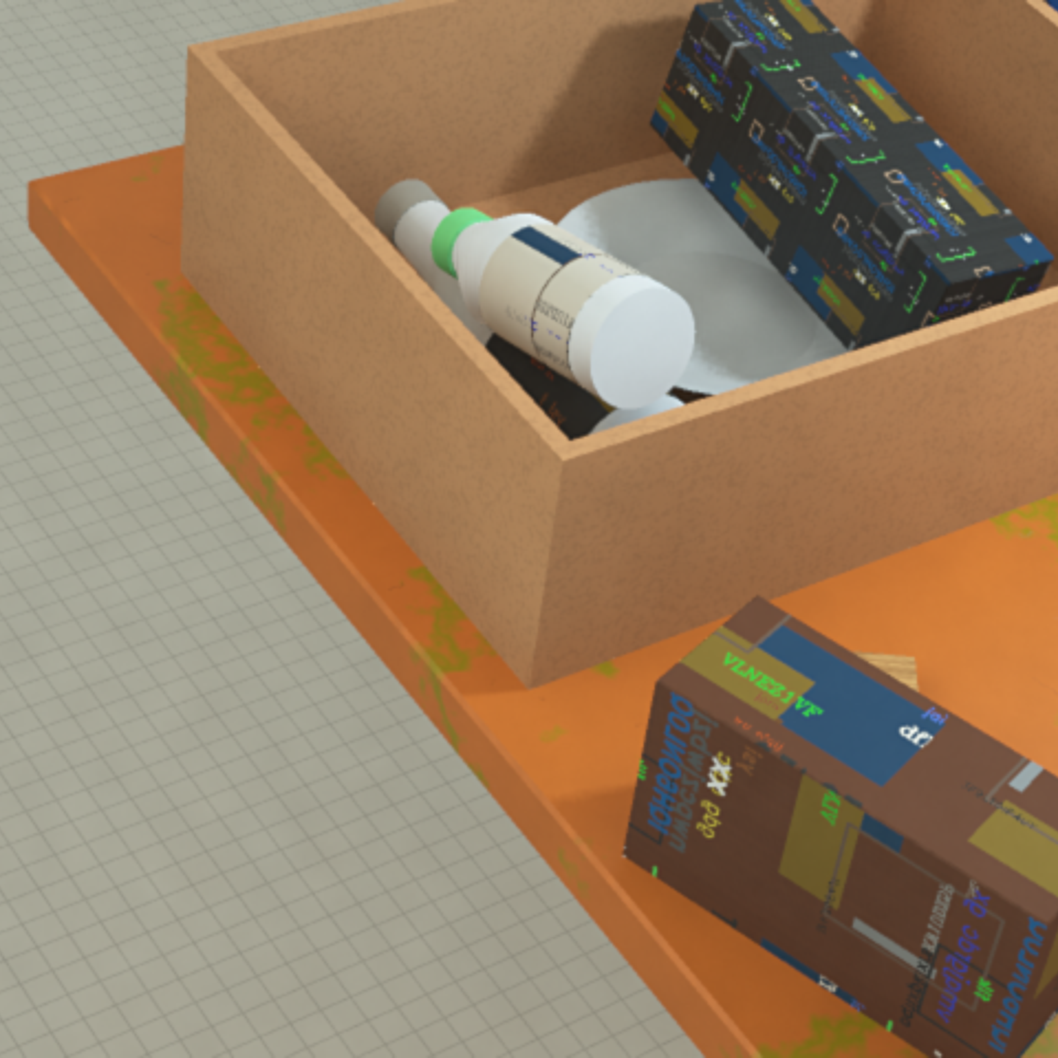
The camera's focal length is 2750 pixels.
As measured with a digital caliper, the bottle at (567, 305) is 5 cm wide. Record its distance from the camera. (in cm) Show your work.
Physical size ≈ 5.0 cm (as stated)
Endpoints: (529, 352), (592, 245)
Size in the image = √((592 - 529)² + (352 - 245)²) = 124 px
Depth = focal length × physical size / size in the image = 2750 × 5.0 / 124 = 110.9 cm
